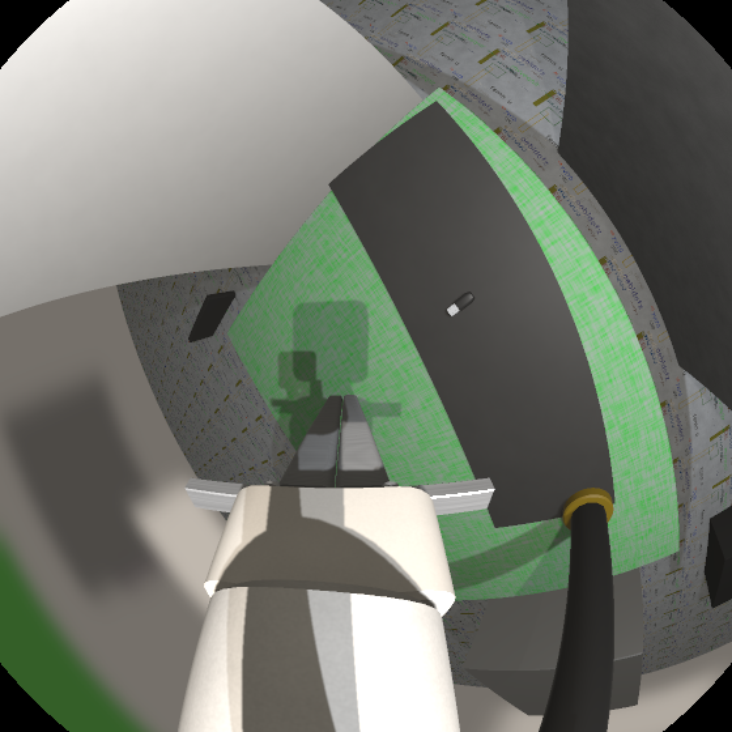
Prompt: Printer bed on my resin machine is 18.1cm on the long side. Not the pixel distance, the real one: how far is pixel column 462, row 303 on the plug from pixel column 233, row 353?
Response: 203.3cm

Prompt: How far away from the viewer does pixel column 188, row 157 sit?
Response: 38.2cm

